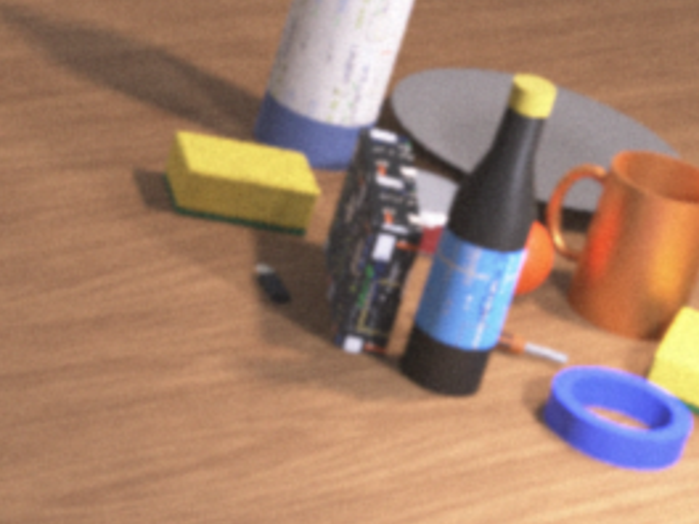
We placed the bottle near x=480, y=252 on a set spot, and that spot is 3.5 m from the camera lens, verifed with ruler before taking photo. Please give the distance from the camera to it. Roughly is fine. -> 3.5 m
